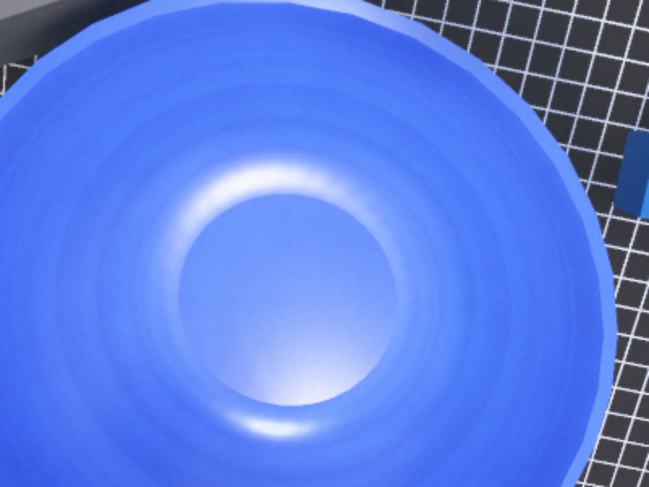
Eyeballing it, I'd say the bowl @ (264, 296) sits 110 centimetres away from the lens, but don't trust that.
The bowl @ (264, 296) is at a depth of 20.2 centimetres.
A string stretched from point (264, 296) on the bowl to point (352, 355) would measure 3 centimetres.
